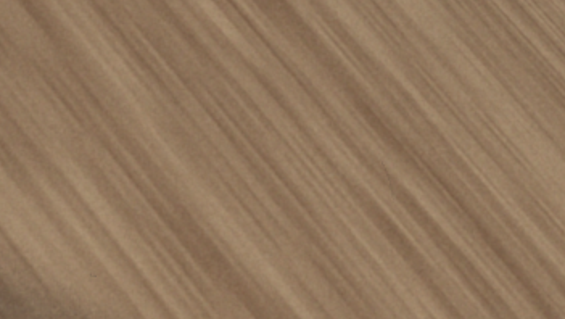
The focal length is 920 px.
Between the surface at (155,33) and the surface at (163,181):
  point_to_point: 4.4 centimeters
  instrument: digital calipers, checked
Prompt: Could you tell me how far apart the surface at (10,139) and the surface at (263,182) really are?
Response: about 6.4 centimeters

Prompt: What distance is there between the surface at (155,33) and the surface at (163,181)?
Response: 4.4 centimeters

